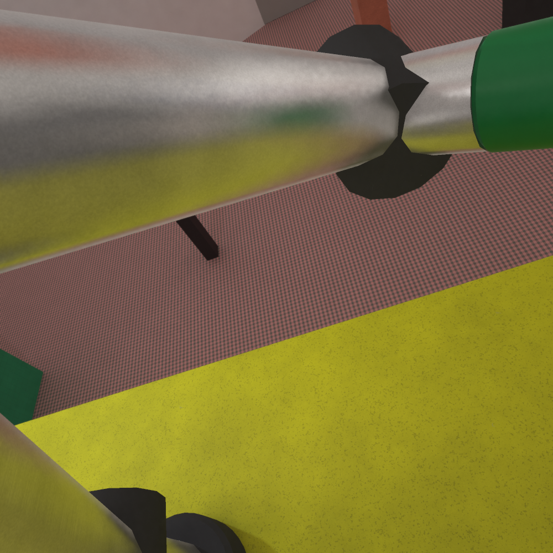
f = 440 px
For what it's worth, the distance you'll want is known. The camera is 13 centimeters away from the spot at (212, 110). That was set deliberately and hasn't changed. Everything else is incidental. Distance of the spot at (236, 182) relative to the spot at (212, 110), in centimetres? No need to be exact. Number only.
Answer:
3
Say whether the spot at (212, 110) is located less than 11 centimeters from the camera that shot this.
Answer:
no
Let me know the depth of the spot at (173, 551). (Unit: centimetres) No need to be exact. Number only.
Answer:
31
